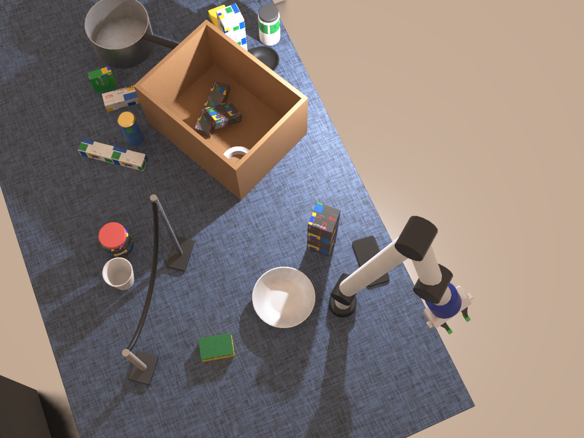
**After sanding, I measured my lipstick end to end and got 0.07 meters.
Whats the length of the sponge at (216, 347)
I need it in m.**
around 0.09 meters

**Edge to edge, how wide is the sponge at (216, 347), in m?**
around 0.06 meters

